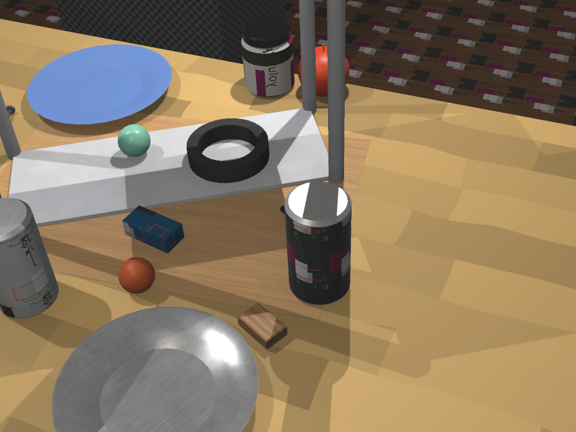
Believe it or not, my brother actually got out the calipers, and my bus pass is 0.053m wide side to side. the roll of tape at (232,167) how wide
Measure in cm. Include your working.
Depth ~ 97.4 cm
Endpoints: (187, 154), (268, 147)
Size in the image = sqrt((268 - 187)**2 + (154 - 147)**2) = 81 px
Focal length ~ 770 px
Actual size = depth * size in the image / focal length = 97.4 * 81 / 770 = 10.2 cm
